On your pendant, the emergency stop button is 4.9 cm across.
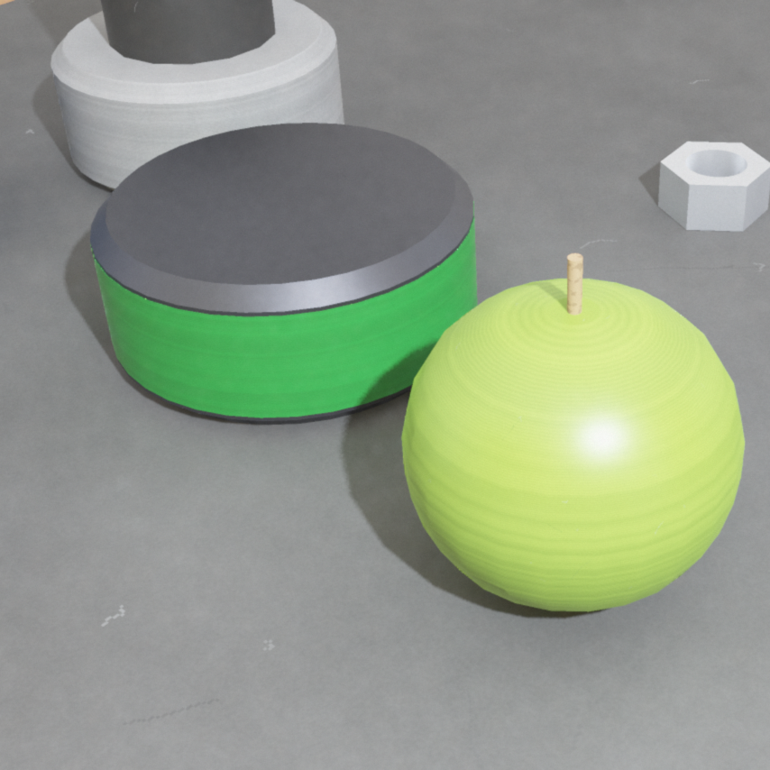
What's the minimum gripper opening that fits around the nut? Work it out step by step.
Depth ≈ 36.0 cm
Edges: (659, 185), (769, 188)
Size in the image = sqrt((769 - 659)^2 + (188 - 185)^2) = 110 px
Focal length ≈ 1350 px
True size = depth * size in the image / focal length = 36.0 * 110 / 1350 = 2.9 cm
